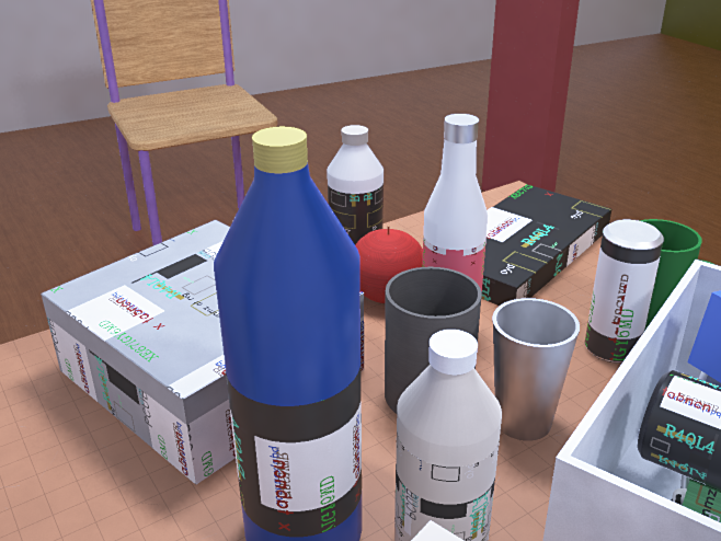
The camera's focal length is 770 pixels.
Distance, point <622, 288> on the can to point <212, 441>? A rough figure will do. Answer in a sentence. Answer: The distance is about 39 cm.
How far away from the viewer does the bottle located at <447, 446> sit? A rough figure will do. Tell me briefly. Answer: Around 48 cm.
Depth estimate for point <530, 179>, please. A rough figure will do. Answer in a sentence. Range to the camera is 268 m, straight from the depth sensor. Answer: That 268 m doesn't fit this picture. I'd estimate 268 cm.
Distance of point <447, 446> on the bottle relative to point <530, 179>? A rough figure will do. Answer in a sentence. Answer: I get 231 cm.
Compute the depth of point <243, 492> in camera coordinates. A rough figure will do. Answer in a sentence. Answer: Point <243, 492> sits about 53 cm away.
